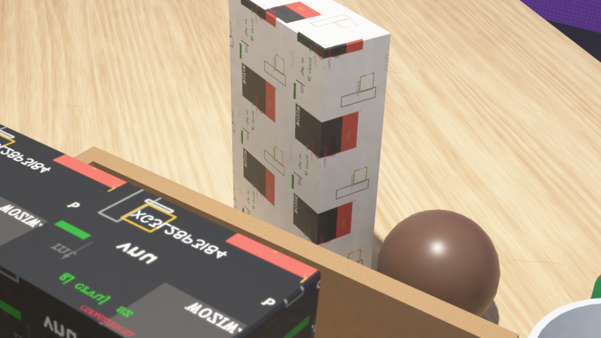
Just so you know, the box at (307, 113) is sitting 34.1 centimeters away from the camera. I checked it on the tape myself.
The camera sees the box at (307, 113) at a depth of 34.1 centimeters.
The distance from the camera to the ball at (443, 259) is 34.5 centimeters.
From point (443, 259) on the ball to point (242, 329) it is 18.6 centimeters.
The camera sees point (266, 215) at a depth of 40.1 centimeters.
